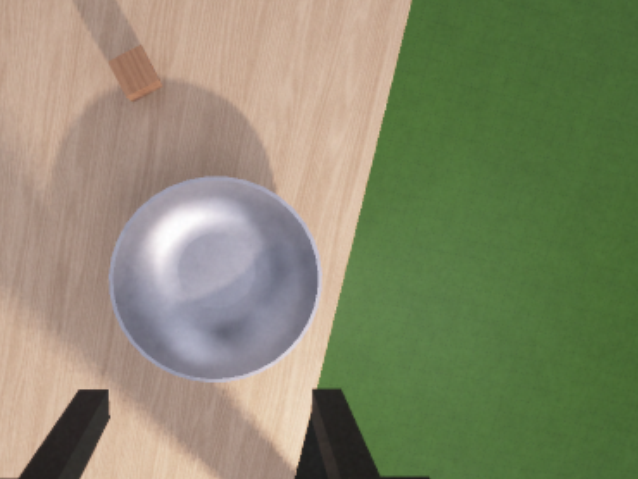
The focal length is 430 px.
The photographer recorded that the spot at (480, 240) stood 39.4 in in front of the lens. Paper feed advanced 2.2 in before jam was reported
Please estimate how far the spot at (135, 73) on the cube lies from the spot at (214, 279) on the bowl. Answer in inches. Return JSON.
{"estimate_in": 5.3}
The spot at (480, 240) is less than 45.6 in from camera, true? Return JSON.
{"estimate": true}
